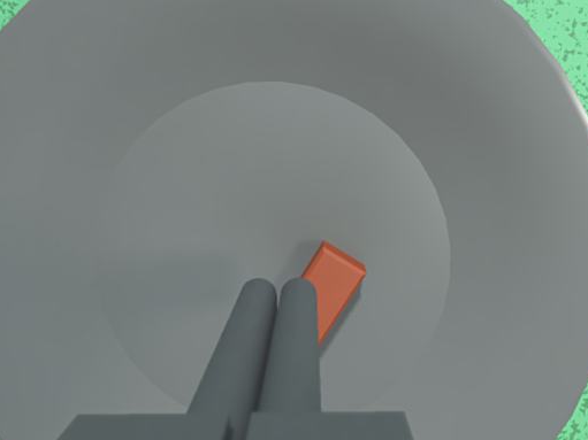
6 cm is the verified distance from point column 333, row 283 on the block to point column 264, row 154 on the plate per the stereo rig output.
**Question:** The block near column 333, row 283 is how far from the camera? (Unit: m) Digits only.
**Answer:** 0.191

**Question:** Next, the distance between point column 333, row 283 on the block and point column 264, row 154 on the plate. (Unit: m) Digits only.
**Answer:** 0.06

